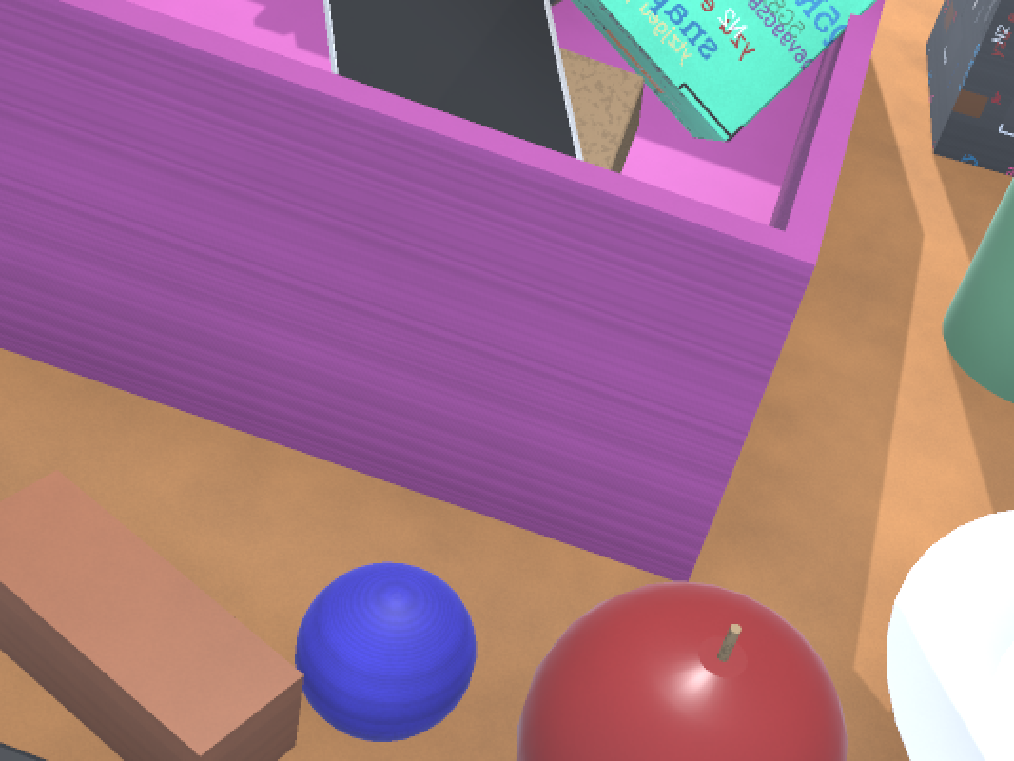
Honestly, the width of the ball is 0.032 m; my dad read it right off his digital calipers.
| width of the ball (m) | 0.032 |
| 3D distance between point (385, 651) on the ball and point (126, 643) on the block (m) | 0.045 |
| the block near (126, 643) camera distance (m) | 0.247 |
